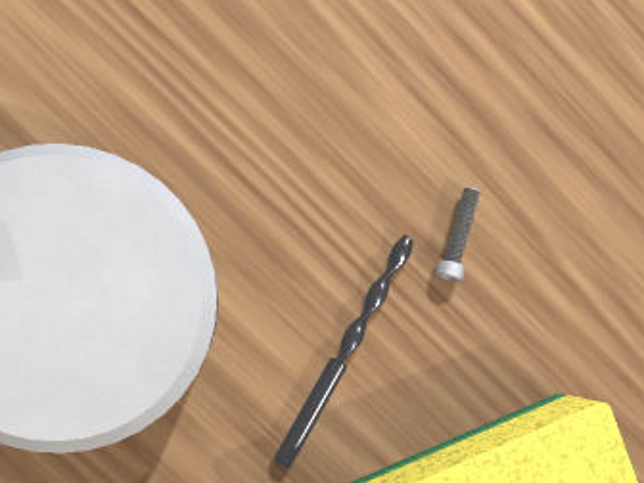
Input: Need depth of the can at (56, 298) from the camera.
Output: Estimated at 174 millimetres.
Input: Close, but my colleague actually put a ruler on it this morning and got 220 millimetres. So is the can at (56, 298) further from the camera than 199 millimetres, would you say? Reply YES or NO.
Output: YES
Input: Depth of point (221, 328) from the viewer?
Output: It's 270 millimetres away.
